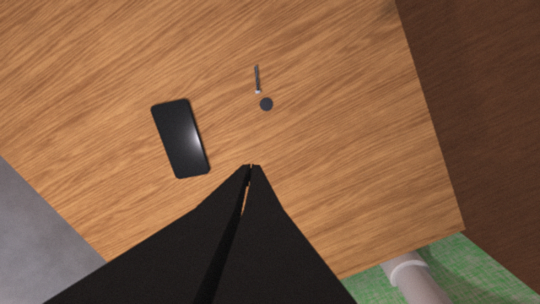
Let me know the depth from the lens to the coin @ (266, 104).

38.2 cm

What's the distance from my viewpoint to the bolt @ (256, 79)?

36.5 cm

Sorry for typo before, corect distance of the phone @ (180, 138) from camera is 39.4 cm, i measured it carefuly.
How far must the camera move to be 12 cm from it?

27.4 cm

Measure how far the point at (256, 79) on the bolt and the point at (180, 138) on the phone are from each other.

17.2 cm

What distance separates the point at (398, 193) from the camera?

44.3 cm

